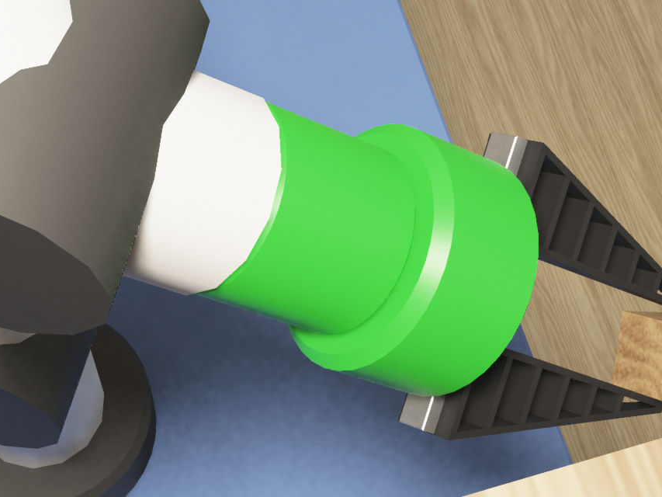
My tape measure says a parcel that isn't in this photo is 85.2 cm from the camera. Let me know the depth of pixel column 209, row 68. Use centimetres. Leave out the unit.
111.3
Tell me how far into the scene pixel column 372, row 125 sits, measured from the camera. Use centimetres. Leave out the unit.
109.6
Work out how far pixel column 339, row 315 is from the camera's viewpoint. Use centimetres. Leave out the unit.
61.5
